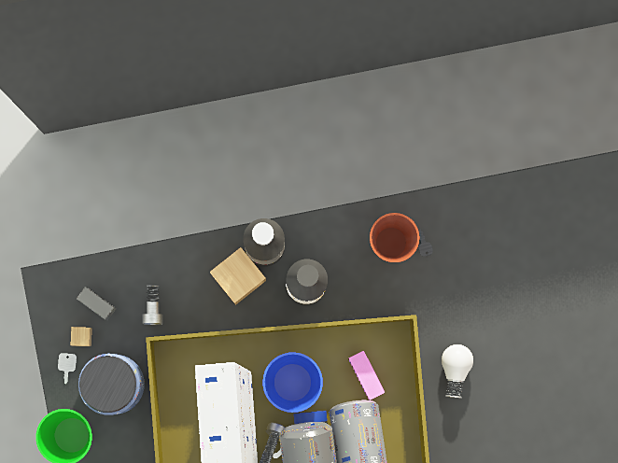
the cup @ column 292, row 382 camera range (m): 2.57
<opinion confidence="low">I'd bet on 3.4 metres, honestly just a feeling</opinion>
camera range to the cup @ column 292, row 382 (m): 2.57
